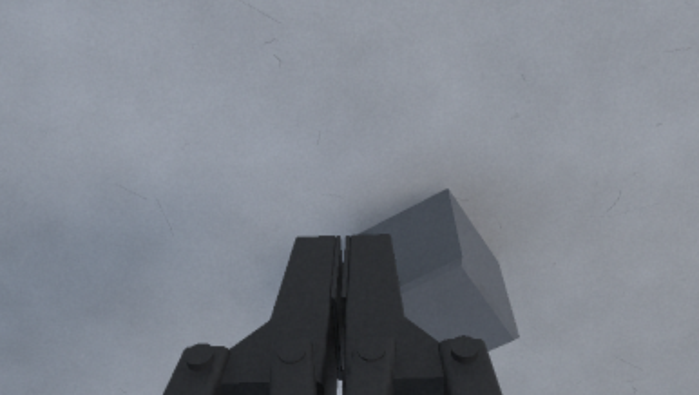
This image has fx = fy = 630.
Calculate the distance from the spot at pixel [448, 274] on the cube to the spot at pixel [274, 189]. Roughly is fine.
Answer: 0.06 meters
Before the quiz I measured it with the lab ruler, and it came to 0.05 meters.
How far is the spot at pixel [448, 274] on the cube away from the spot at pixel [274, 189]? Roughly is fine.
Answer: 0.05 meters
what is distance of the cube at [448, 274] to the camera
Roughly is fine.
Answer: 0.14 meters
